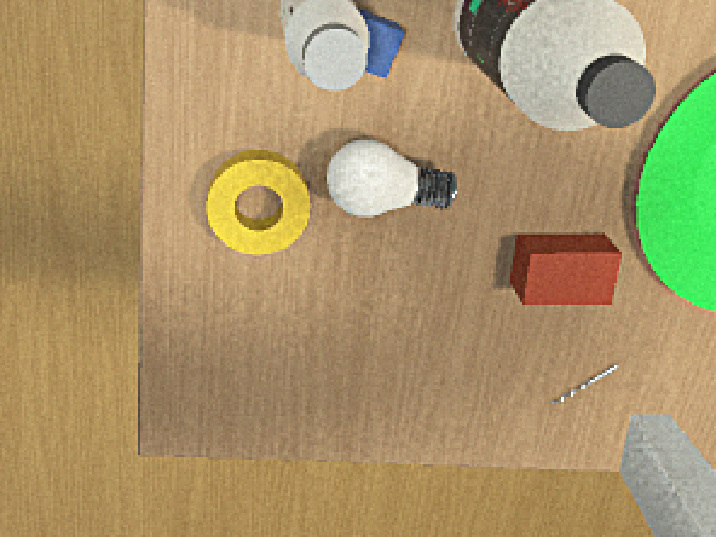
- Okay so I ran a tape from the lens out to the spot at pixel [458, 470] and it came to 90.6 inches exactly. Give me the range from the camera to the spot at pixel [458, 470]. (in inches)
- 90.6 inches
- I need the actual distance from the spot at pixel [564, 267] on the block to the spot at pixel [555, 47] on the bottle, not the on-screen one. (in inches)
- 10 inches
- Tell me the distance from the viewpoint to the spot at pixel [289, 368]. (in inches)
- 30.1 inches
